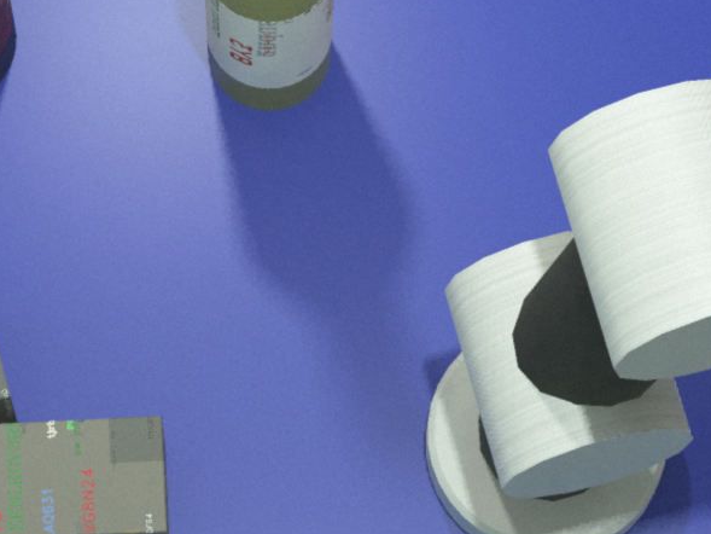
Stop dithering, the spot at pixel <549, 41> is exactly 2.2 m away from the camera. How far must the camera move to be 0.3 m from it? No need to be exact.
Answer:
1.9 m
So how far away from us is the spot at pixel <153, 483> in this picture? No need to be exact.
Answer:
2 m
